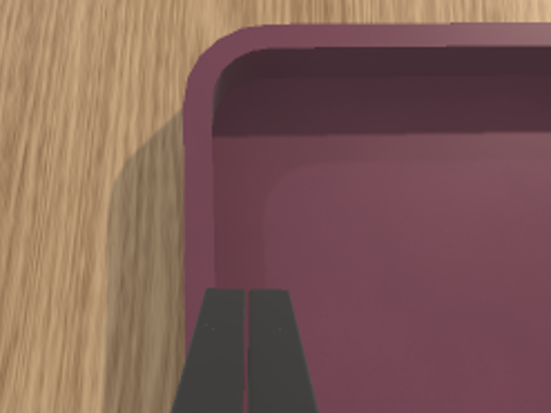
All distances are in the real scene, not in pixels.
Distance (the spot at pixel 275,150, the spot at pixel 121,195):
0.049 meters
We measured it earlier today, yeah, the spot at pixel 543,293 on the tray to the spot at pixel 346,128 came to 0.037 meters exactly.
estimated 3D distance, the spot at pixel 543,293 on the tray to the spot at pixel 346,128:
0.037 meters
